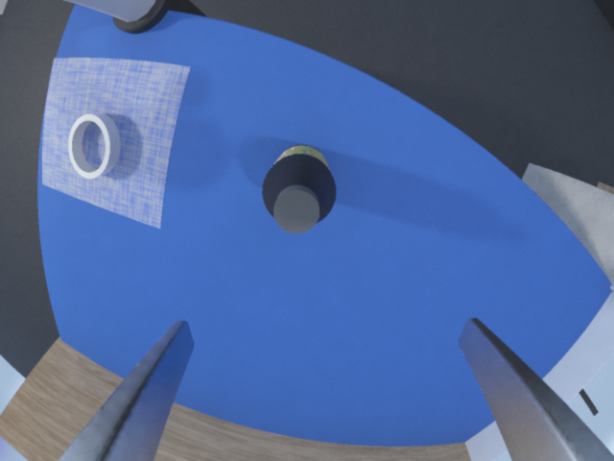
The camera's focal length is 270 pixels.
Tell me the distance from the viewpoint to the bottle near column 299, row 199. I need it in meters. 0.17
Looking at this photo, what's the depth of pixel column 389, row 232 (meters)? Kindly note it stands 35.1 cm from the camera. 0.351
